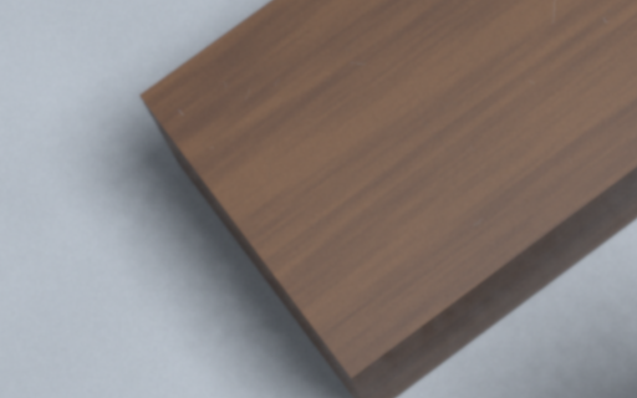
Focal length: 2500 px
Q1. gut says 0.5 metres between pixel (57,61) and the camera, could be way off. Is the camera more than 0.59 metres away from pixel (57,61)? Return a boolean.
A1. False

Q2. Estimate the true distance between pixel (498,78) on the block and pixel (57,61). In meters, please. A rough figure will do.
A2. ~0.08 metres.

